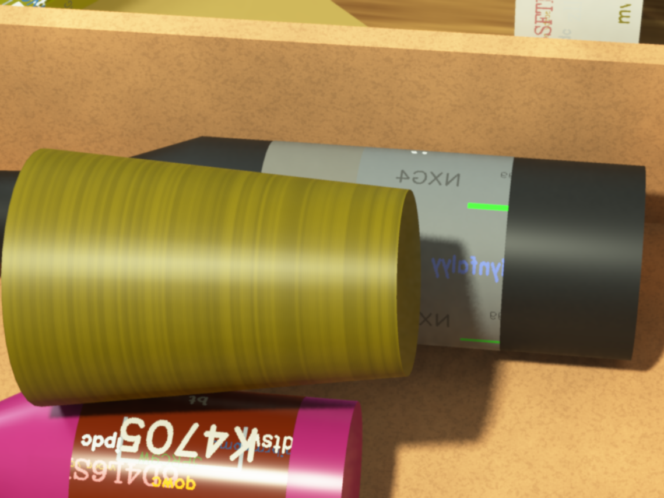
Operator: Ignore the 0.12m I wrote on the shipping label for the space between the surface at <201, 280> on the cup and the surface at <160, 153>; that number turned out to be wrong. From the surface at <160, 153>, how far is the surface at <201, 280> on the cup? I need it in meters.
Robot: 0.116
